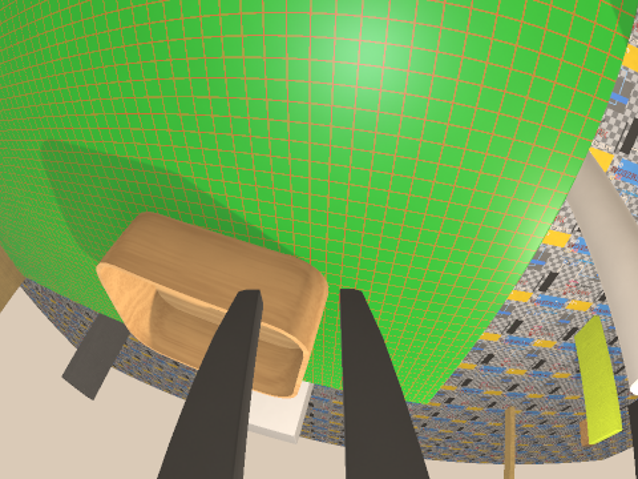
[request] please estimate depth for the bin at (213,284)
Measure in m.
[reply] It's roughly 0.216 metres from the lens.
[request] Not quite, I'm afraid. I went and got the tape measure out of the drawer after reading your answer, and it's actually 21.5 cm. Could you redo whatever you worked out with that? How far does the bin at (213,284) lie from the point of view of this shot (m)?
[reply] It's 0.215 metres, as stated.
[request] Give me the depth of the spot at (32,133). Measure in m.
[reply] The camera is 0.224 metres from the spot at (32,133).
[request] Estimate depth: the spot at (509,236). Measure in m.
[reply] Depth: 0.181 metres.
